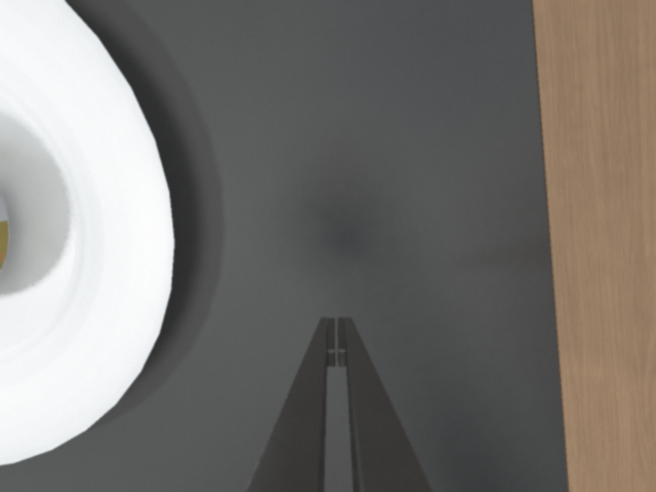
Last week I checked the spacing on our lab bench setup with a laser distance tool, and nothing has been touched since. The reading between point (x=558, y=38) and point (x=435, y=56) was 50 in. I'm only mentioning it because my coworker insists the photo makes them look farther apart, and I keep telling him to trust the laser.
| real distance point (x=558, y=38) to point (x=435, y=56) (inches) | 50 |
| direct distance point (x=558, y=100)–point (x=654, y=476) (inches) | 57.7 |
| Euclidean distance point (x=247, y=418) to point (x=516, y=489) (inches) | 7.7 |
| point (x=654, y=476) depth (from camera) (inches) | 56.8 |
